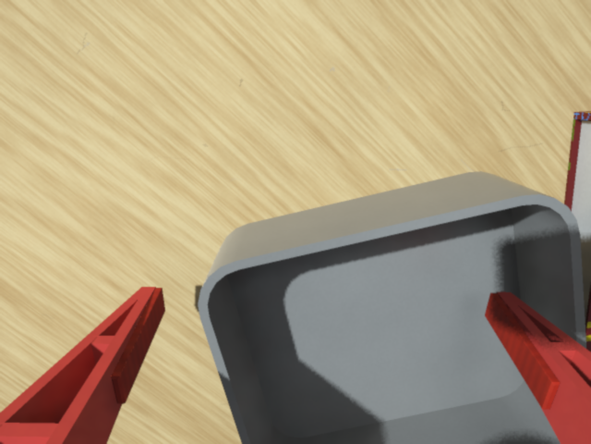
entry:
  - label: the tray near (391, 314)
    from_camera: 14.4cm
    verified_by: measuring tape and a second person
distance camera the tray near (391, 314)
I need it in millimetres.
144 mm
